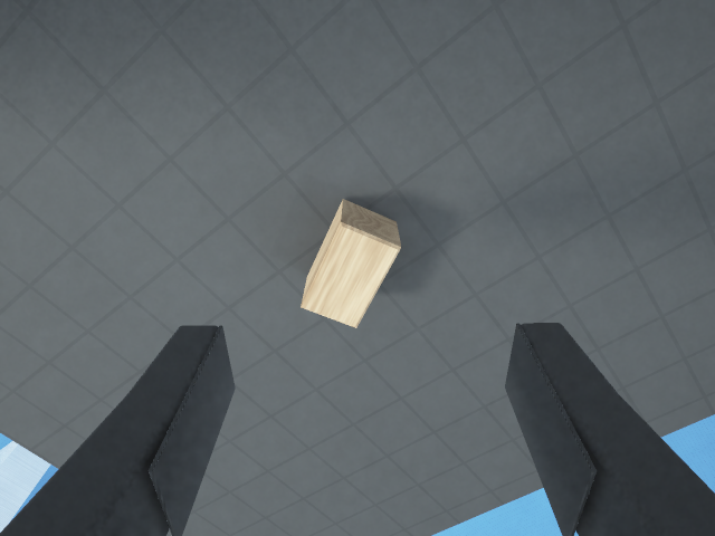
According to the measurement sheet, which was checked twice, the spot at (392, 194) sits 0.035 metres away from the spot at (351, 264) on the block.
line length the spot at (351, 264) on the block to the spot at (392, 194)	0.035 metres
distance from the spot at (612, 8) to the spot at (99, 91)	0.176 metres
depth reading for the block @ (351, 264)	0.159 metres
